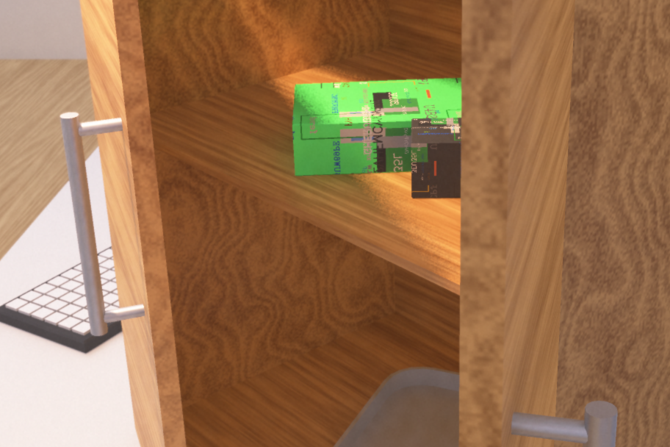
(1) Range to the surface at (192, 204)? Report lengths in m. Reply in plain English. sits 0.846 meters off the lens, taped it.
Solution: From what you told me, 0.846 meters.
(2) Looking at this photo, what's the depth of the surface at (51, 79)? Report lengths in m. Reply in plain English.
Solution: Depth: 3.744 meters.
